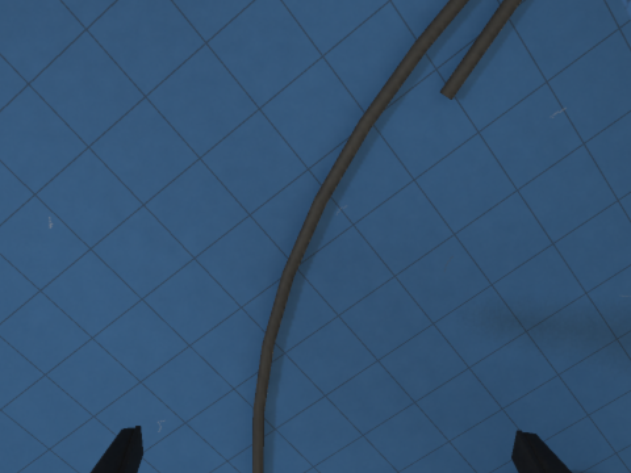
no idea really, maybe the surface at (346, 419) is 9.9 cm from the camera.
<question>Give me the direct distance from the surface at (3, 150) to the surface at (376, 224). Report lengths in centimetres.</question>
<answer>11.8</answer>
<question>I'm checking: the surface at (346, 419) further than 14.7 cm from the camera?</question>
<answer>yes</answer>
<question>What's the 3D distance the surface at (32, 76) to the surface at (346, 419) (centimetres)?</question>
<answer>15.8</answer>
